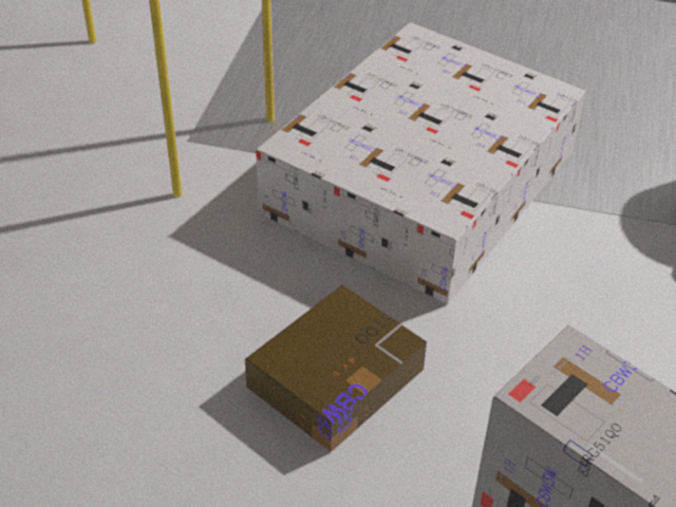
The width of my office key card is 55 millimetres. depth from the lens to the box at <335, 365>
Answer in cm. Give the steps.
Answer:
True size ≈ 9.3 cm
Edges: (279, 412), (388, 315)
Apparent size = sqrt((388 - 279)^2 + (412 - 315)^2) = 146 px
Focal length ≈ 1040 px
Depth = focal length * true size / apparent size = 1040 * 9.3 / 146 = 66.2 cm
